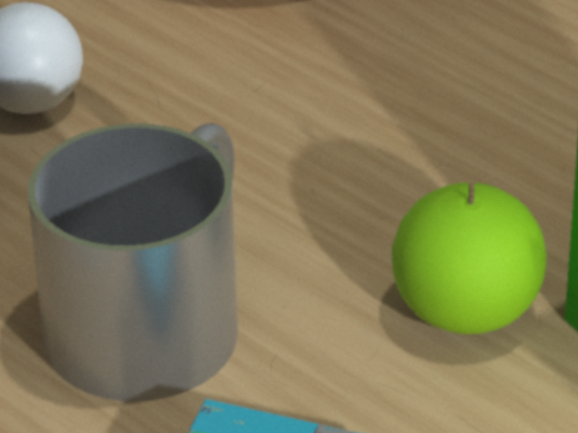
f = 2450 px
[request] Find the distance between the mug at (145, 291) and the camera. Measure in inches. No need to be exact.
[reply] 39 in
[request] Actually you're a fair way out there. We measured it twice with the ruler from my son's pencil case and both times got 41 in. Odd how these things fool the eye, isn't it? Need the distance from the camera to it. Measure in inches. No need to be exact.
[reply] 41 in
